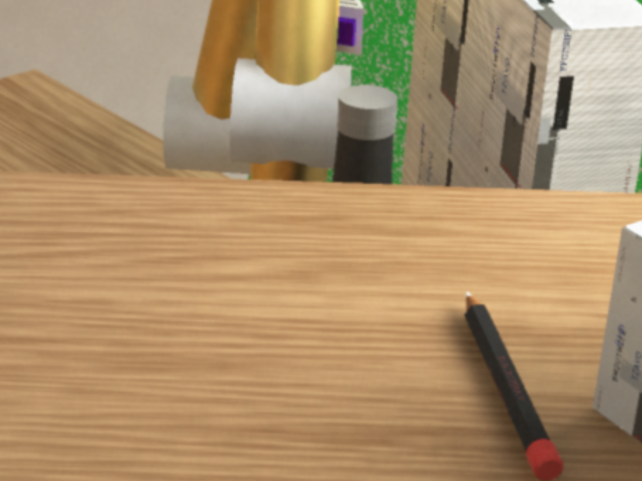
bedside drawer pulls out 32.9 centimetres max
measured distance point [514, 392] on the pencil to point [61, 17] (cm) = 335.3
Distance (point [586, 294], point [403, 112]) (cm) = 82.8
